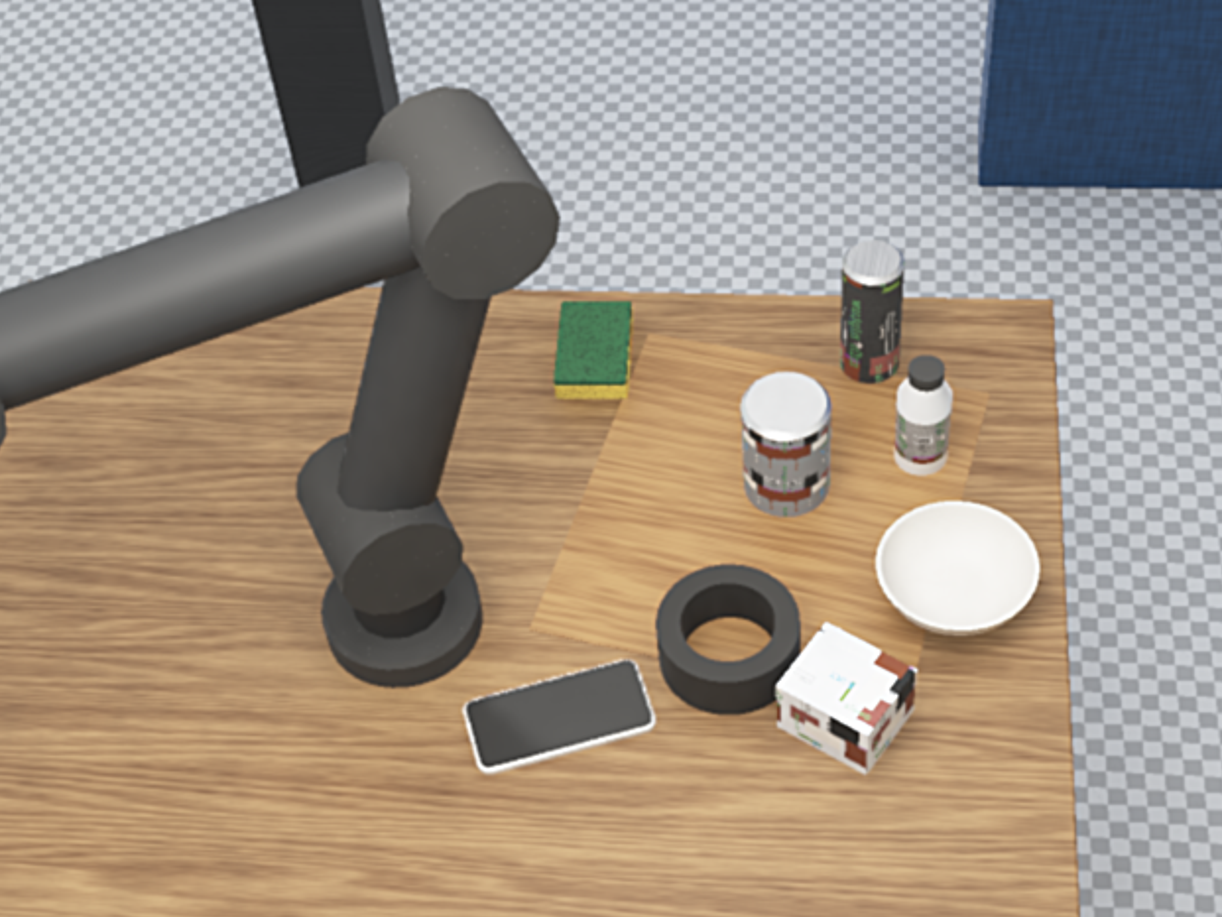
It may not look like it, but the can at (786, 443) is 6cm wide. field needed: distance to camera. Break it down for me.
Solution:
Actual span = 6.0 cm (from the question)
Edges: (742, 444), (829, 444)
Apparent span = 829 - 742 = 87 px
Focal length ≈ 2090 px
Depth = focal length × actual span / apparent span = 2090 × 6.0 / 87 = 144.1 cm
